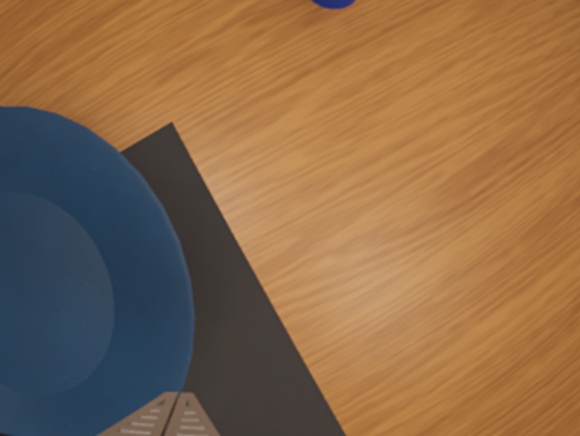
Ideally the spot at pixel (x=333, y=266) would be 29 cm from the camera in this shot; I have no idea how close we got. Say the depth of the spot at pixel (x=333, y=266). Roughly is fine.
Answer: 22 cm
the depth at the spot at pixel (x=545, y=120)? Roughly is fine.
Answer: 23 cm
